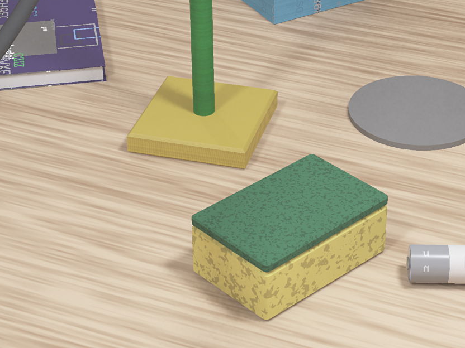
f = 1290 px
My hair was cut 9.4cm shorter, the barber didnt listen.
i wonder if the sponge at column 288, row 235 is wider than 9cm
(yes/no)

no

